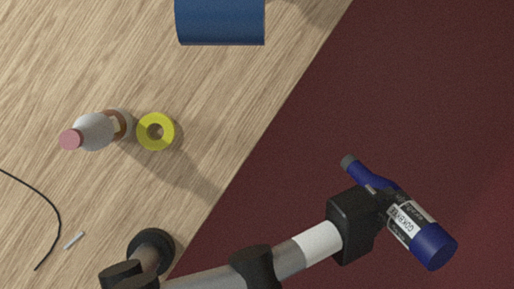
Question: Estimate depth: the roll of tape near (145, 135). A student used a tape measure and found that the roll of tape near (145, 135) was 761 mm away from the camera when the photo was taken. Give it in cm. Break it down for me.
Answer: Distance = 76.1 cm (as stated)
Answer: 76.1 cm
